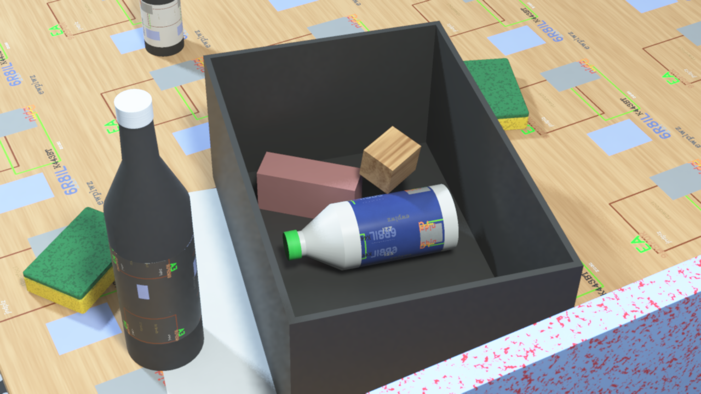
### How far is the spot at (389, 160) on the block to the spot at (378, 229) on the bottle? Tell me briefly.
73mm or so.

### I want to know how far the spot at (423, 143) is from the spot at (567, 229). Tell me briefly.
It's about 205mm.

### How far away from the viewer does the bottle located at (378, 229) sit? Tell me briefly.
1183mm, roughly.

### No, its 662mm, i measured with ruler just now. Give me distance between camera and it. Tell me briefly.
The camera is 662mm from the bottle located at (378, 229).

